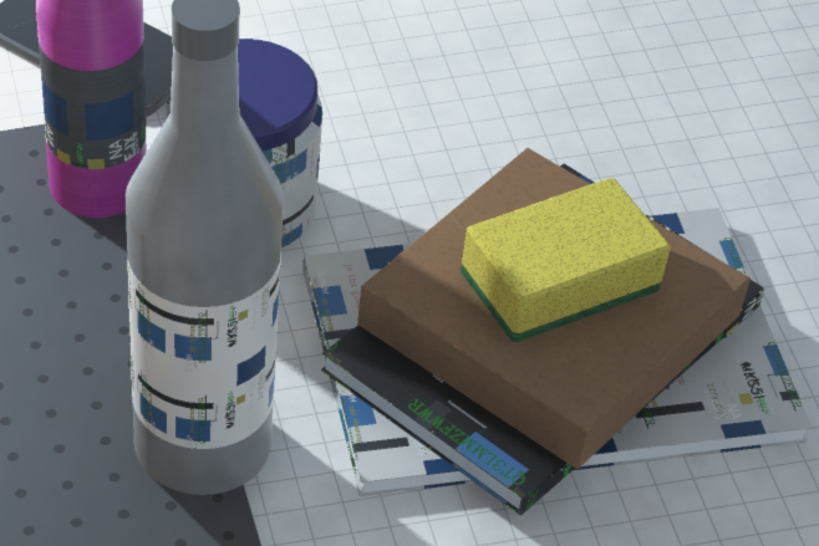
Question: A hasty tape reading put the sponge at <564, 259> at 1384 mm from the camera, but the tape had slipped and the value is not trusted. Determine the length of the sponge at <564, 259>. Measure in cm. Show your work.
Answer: Depth ≈ 111.5 cm
Opposite edges: (475, 290), (653, 226)
Apparent span = √((653 − 475)² + (290 − 226)²) = 189 px
Focal length ≈ 2090 px
Real span = depth × apparent span ÷ focal length = 111.5 × 189 ÷ 2090 = 10.1 cm
